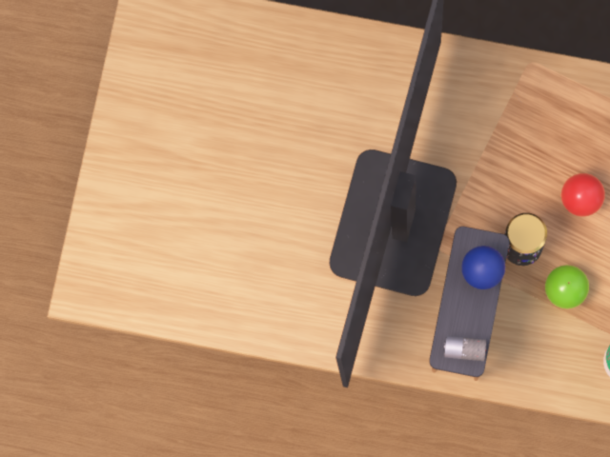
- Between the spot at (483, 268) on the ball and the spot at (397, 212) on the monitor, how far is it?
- 0.16 metres
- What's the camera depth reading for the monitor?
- 3.25 metres
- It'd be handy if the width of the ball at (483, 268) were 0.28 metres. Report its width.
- 0.06 metres
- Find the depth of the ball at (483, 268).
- 3.21 metres
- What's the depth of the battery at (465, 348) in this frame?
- 3.22 metres
